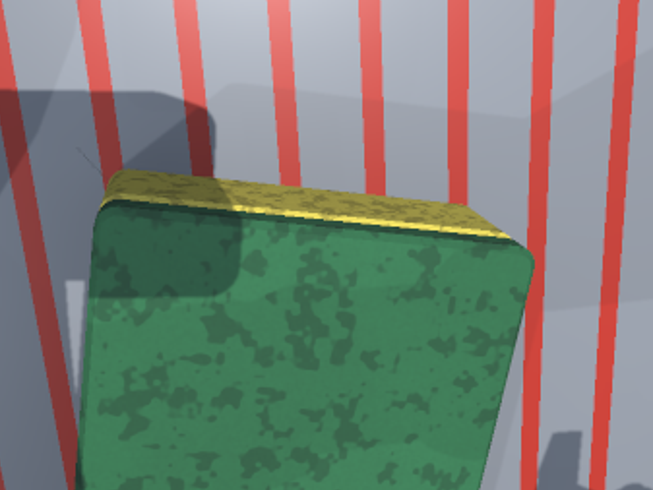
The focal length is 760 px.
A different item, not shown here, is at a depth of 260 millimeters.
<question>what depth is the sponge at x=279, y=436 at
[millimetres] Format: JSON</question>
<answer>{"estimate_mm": 113}</answer>
